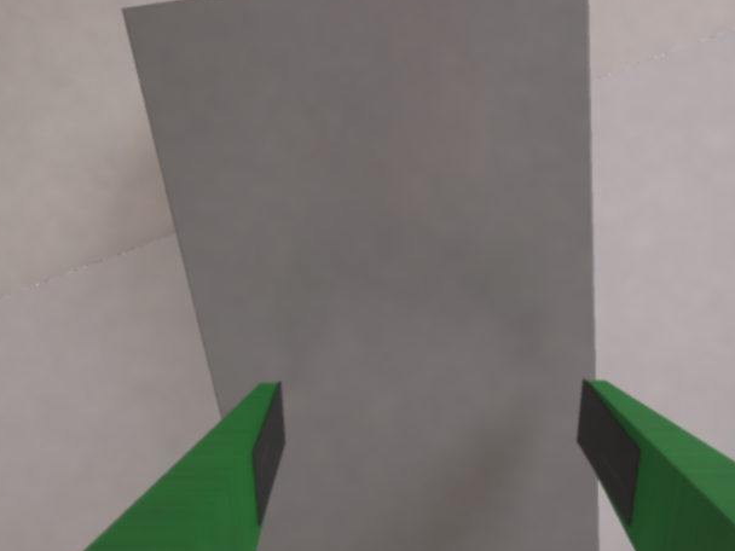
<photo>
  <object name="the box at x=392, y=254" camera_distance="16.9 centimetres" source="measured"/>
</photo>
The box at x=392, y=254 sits 16.9 centimetres from the camera.
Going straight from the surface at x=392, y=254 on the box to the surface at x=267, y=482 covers 7.5 centimetres.
